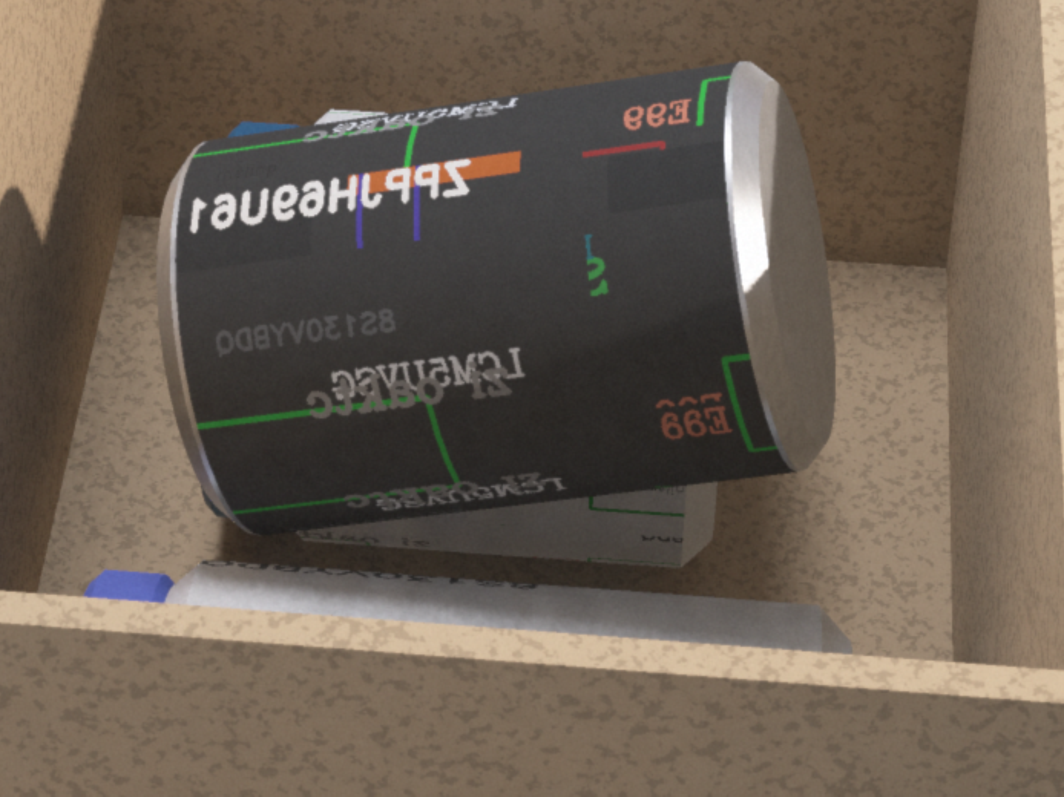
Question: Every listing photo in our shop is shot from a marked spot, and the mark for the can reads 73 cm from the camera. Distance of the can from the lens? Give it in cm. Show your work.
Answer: Distance from the camera ≈ 73.0 cm, as given
No estimate is needed, so the answer is 73.0 cm.
